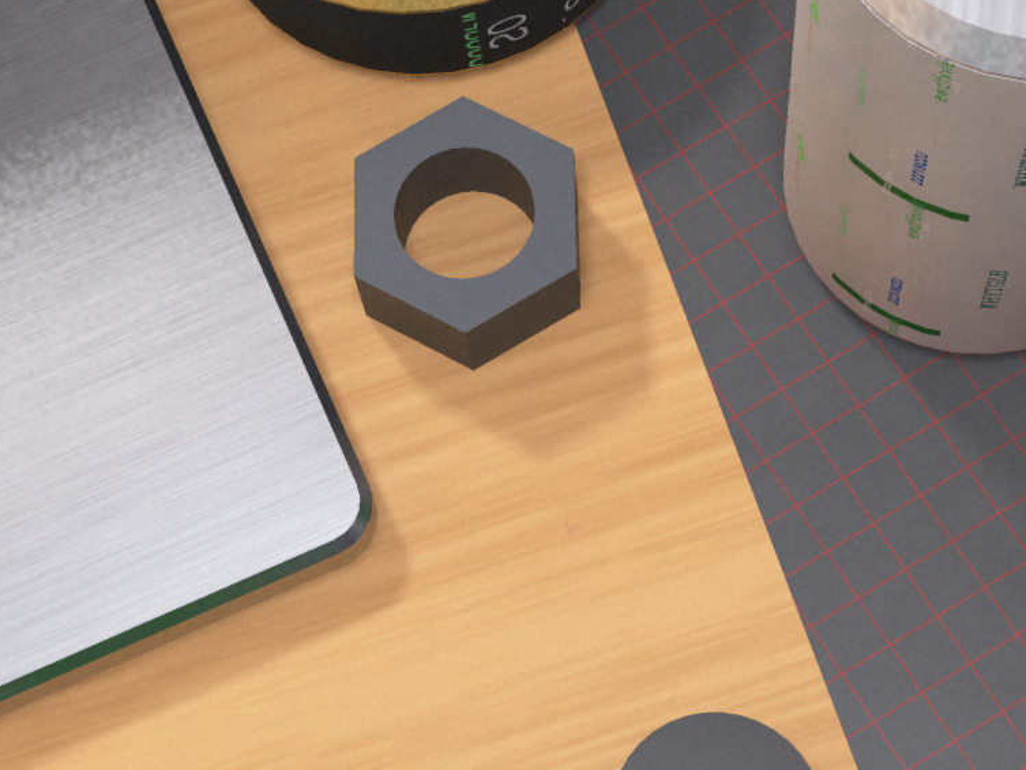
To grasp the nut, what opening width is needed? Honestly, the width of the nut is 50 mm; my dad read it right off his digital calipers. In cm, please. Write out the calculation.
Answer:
Physical size = 5.0 cm (your figure)
So the width is 5.0 cm.
